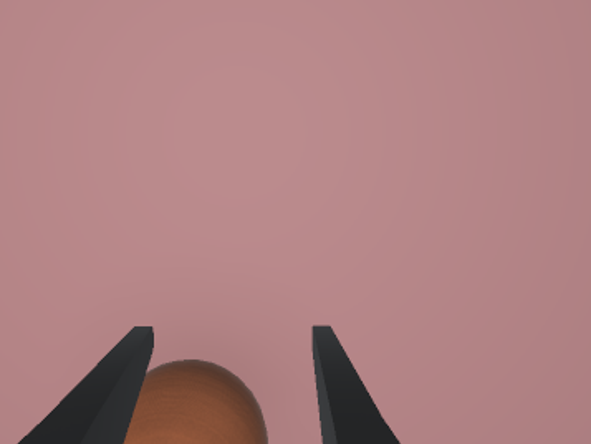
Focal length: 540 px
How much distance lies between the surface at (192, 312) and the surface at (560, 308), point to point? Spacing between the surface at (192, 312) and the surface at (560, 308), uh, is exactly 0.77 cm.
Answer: That 0.77 cm doesn't fit this picture. I'd estimate 13.8 cm.
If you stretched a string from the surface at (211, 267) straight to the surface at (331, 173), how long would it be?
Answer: 5.9 cm
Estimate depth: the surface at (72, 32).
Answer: 18.9 cm
